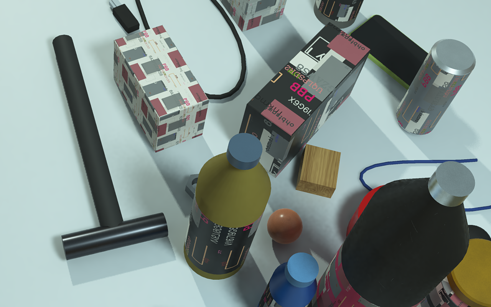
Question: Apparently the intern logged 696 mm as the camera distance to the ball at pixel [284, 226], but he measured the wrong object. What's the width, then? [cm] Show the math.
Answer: Depth: about 82.5 cm
Opposite edges: (267, 226), (302, 226)
Span in the image = 302 - 267 = 35 px
Focal length: about 750 px
True span = depth * span in the image / focal length = 82.5 * 35 / 750 = 3.9 cm
